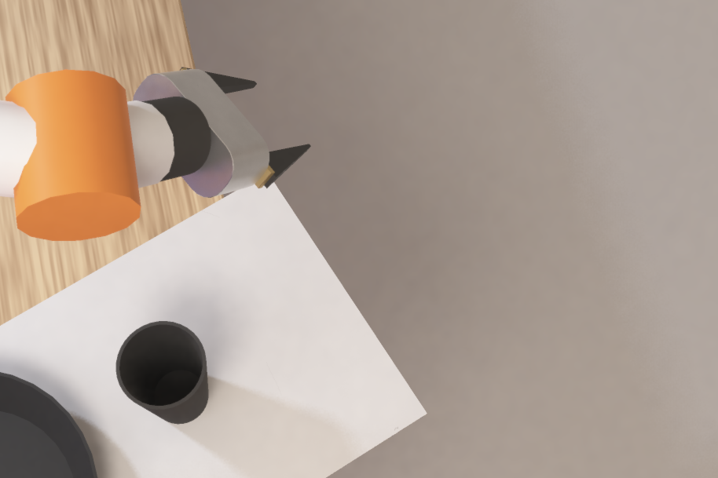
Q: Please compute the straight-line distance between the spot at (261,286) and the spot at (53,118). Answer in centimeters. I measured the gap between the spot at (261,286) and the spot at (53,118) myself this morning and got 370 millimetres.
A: 37cm.
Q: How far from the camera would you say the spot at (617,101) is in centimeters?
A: 189.2cm.
